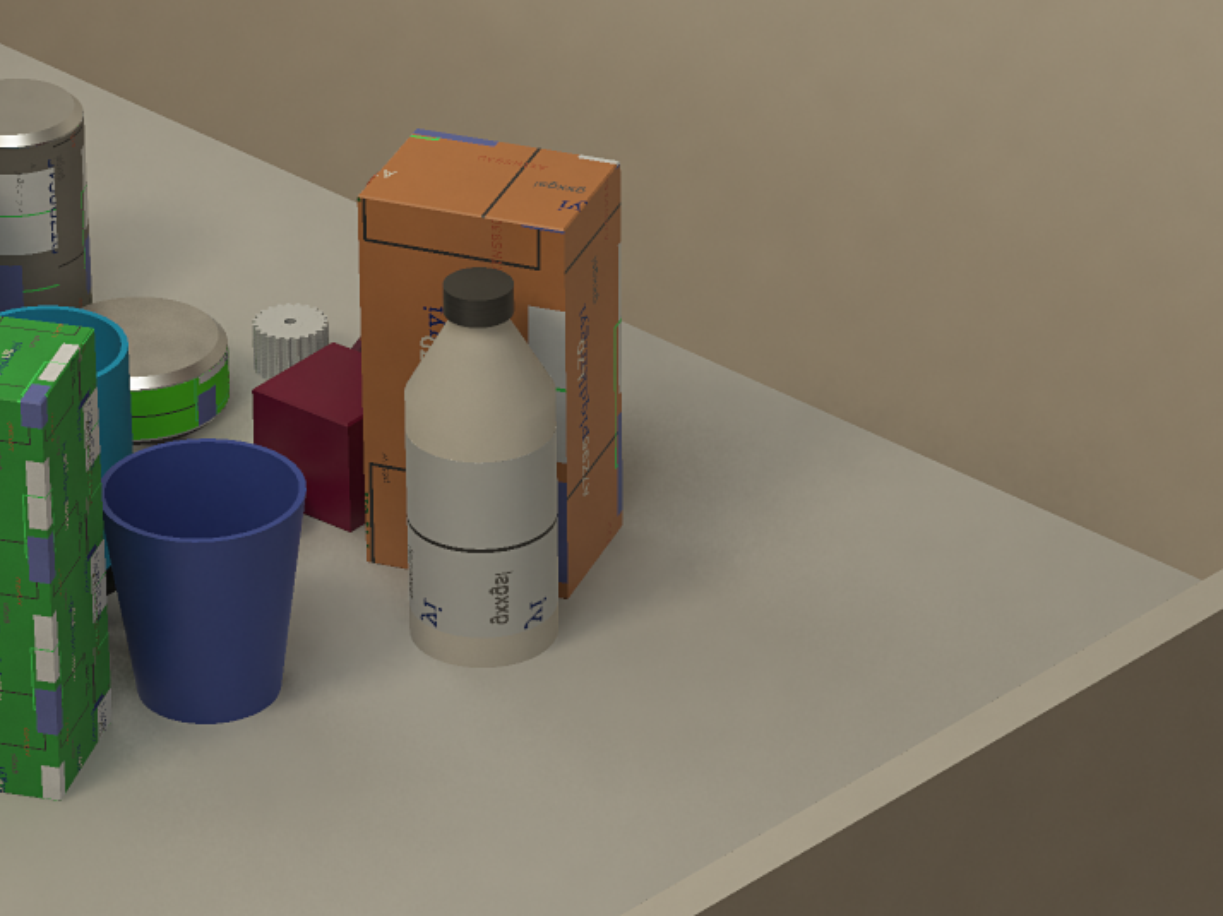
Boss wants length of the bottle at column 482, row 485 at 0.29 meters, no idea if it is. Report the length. Roughly 0.18 meters at its longest.
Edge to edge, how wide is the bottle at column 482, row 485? roughly 0.06 meters
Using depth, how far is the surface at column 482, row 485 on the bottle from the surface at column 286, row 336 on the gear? Looks like 0.28 meters.
